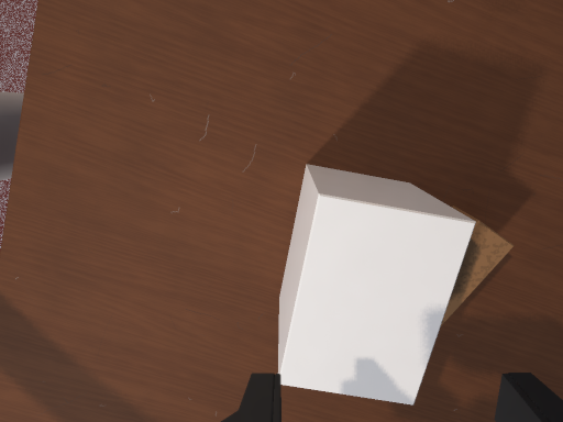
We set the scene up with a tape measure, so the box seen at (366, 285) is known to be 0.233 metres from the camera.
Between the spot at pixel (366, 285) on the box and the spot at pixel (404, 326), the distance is 0.04 metres.
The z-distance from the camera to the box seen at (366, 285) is 0.233 metres.
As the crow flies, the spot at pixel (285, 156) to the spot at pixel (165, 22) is 0.149 metres.
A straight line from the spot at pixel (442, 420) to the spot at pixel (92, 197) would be 0.442 metres long.
